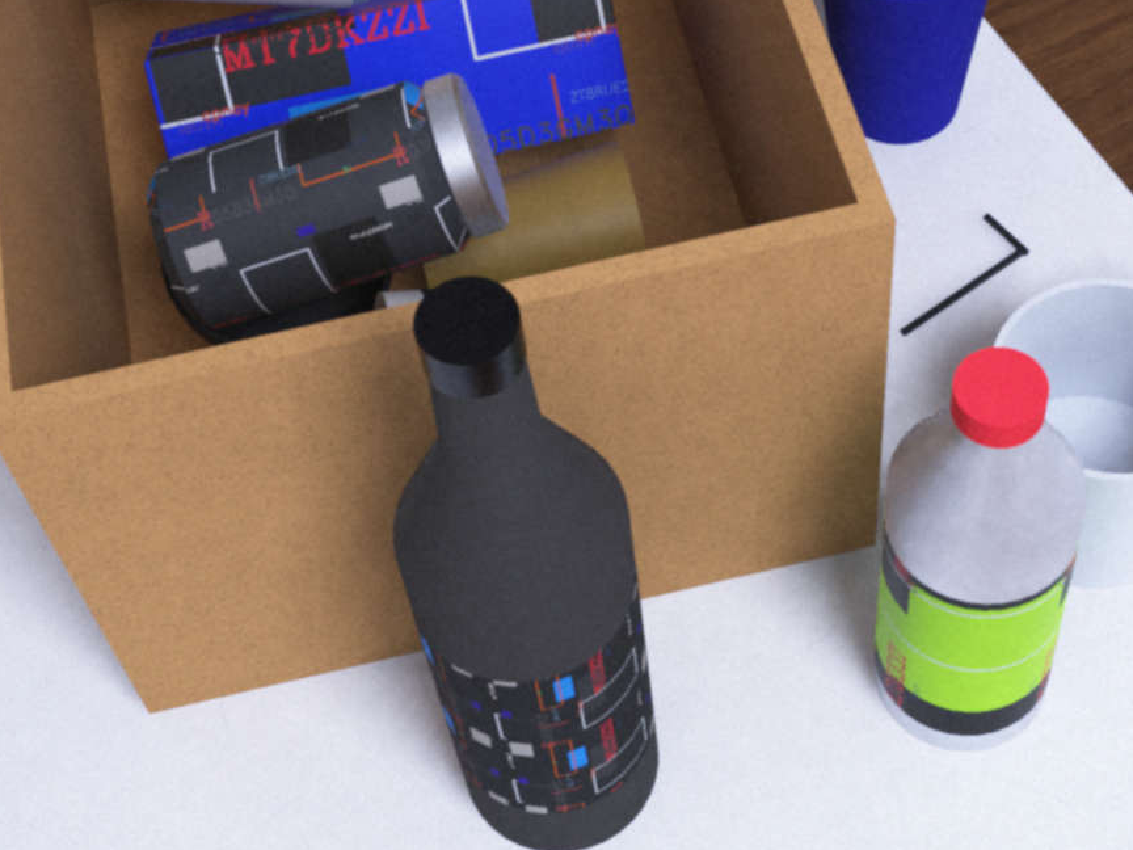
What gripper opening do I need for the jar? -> About 6.7 cm.
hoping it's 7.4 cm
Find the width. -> About 6.7 cm.
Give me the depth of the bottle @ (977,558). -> About 72 cm.
